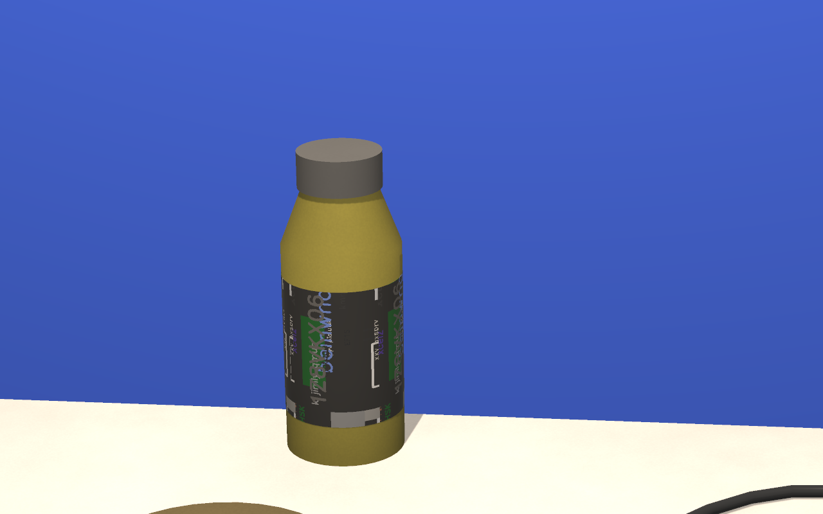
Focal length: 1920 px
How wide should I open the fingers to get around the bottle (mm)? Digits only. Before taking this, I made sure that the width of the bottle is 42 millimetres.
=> 42
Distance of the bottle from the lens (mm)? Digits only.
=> 658
